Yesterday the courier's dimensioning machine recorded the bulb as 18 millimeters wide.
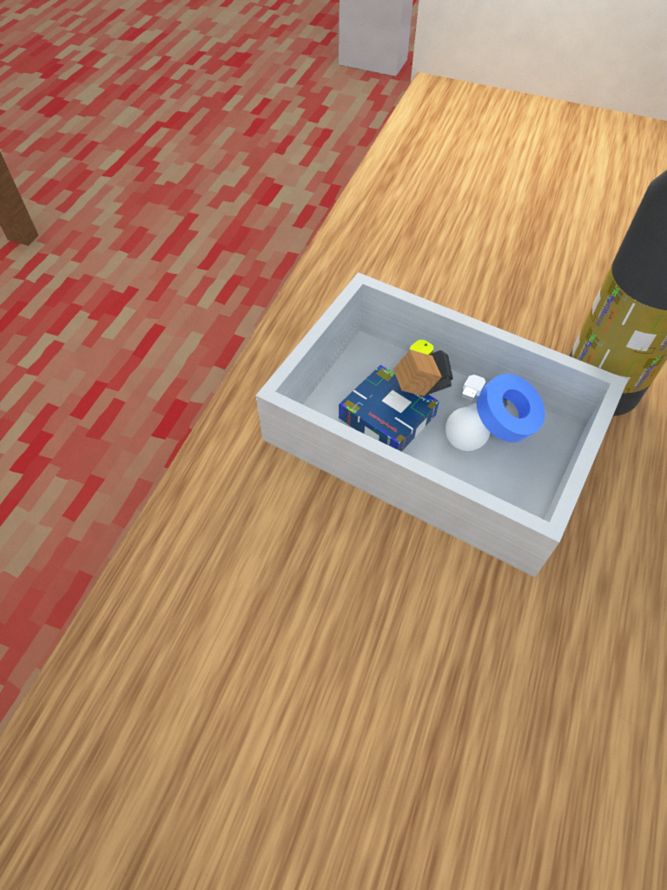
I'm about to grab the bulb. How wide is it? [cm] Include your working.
Real size = 1.8 cm, as given
Answer: 1.8 cm
